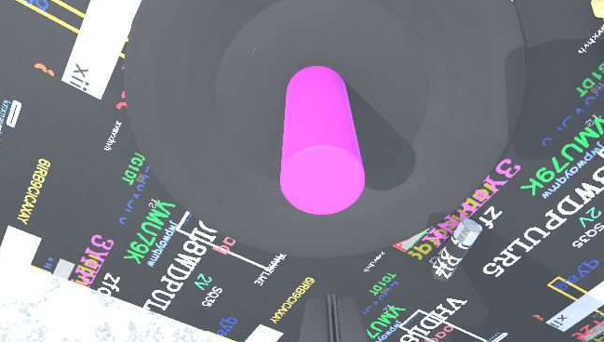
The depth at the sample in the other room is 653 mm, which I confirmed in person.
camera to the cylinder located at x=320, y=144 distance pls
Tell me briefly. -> Looks like 173 mm.
